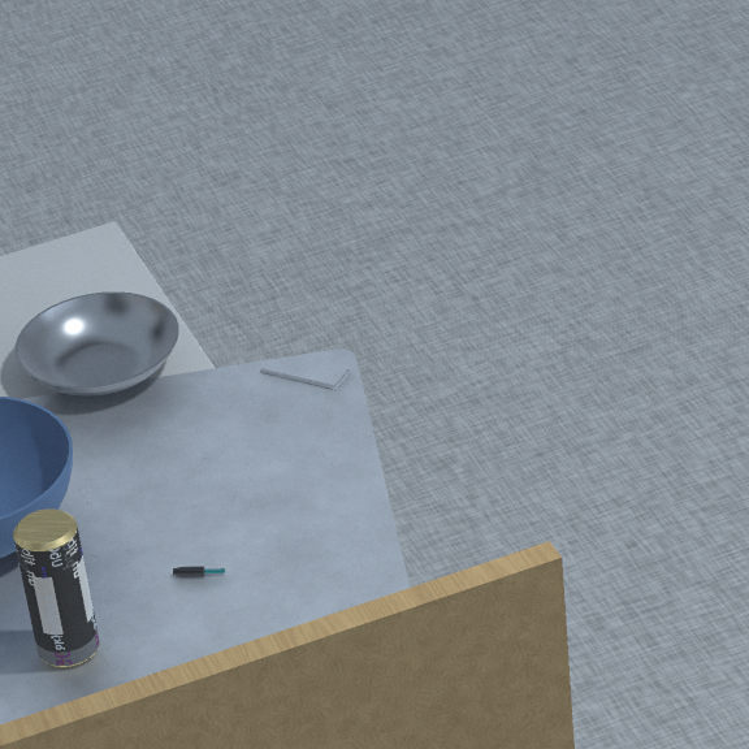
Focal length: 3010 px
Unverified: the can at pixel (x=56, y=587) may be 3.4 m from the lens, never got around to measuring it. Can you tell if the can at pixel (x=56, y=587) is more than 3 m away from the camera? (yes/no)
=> No
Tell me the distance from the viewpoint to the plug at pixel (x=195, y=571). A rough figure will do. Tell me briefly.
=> Roughly 2.6 m.
